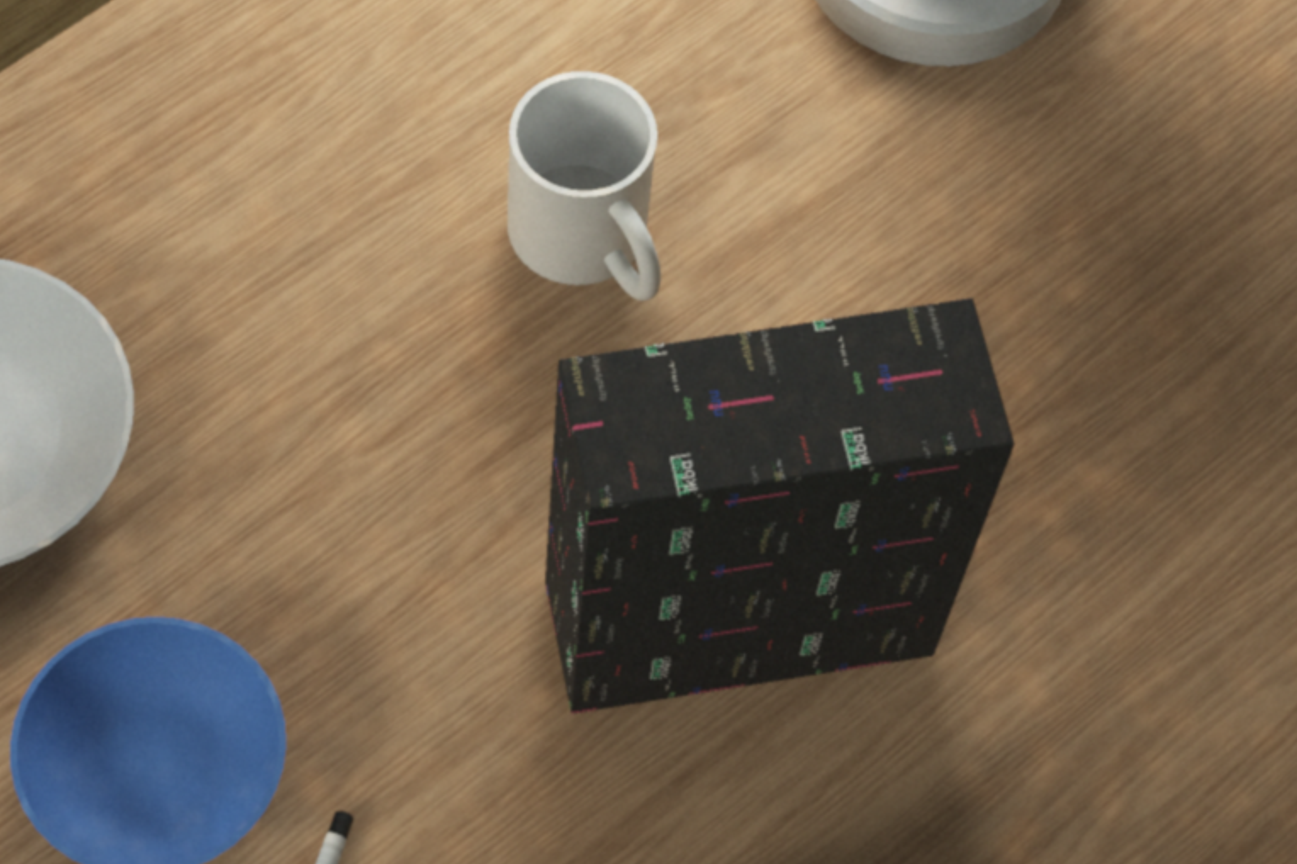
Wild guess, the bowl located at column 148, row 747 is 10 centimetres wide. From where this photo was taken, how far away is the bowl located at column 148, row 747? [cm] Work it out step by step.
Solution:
Physical size ≈ 11.8 cm
Endpoints: (51, 844), (244, 650)
Size in the image = sqrt((244 - 51)^2 + (844 - 650)^2) = 274 px
Focal length ≈ 2890 px
Distance from the camera = focal length * physical size / size in the image = 2890 * 11.8 / 274 = 124.5 cm
